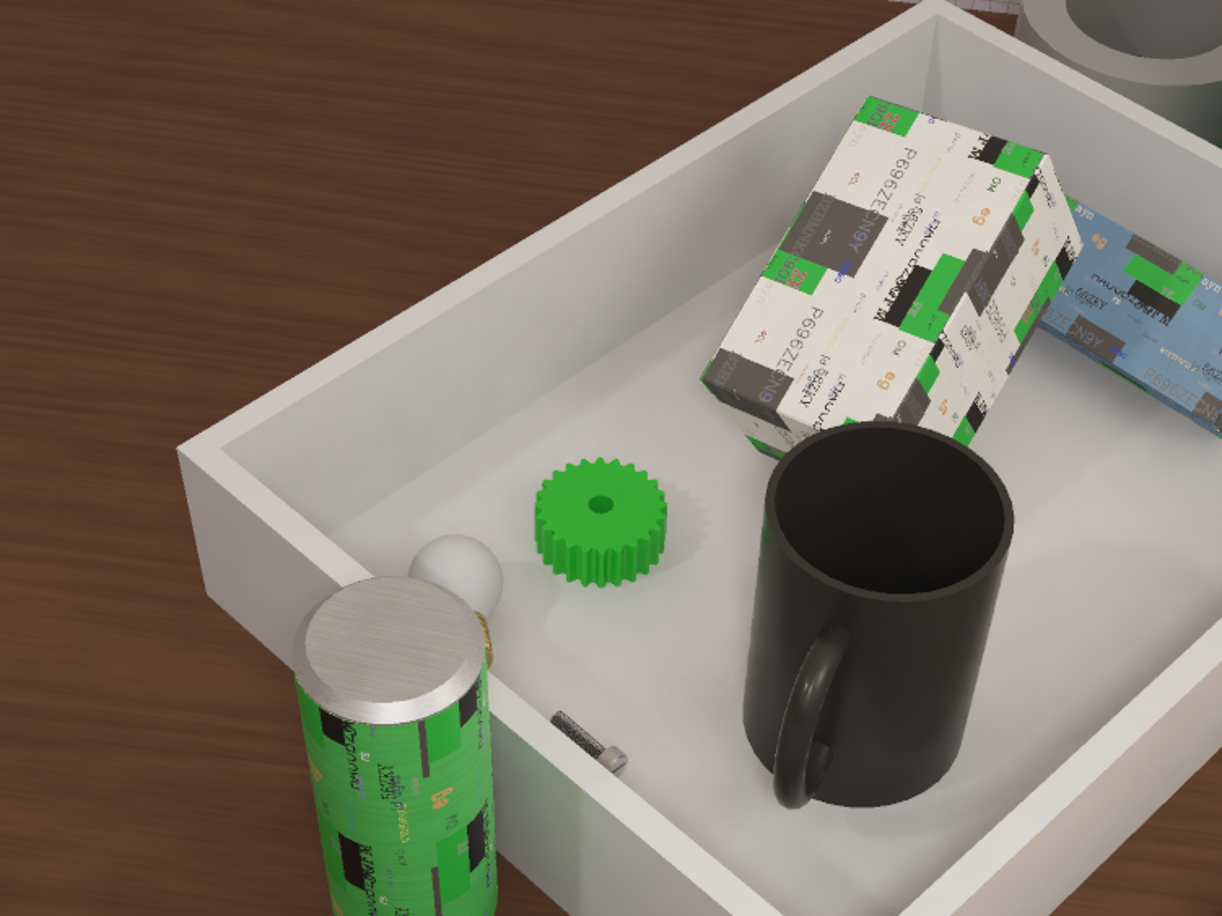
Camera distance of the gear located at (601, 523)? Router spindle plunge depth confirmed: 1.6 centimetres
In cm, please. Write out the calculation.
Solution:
Real span ≈ 4.7 cm
Edge pixels: (536, 523), (666, 523)
Apparent span = 666 - 536 = 130 px
Focal length ≈ 2030 px
Depth = focal length × real span / apparent span = 2030 × 4.7 / 130 = 73.4 cm
